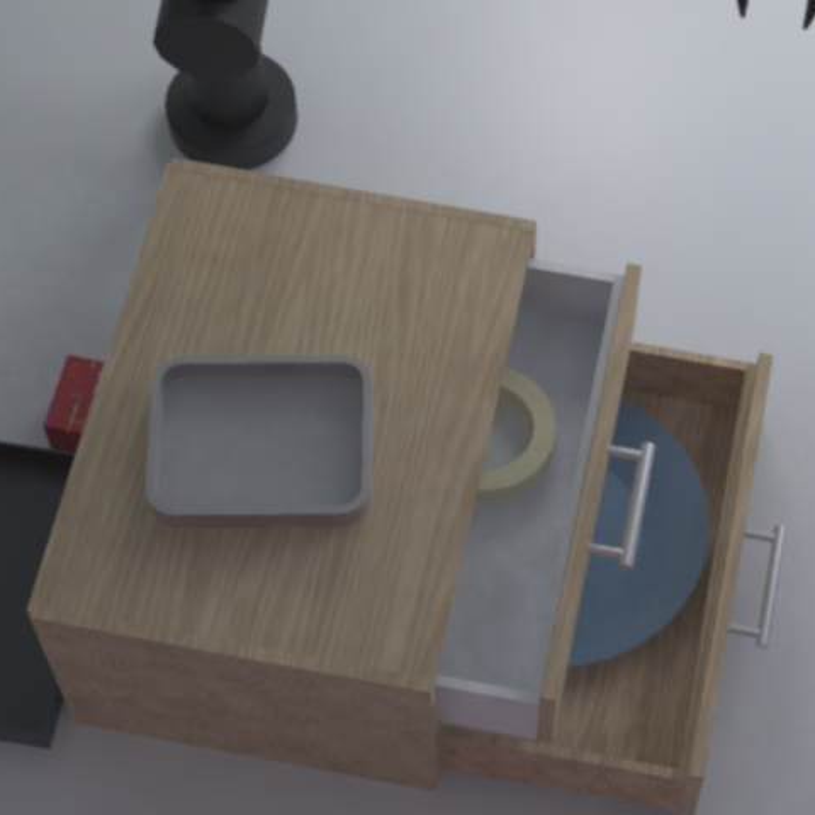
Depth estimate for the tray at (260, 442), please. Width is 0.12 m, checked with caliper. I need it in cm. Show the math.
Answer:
Physical size = 12.0 cm (from the question)
Edge pixels: (148, 441), (370, 441)
Size in pixels = 370 - 148 = 222 px
Focal length ≈ 2390 px
Distance = focal length * physical size / size in pixels = 2390 * 12.0 / 222 = 129.2 cm
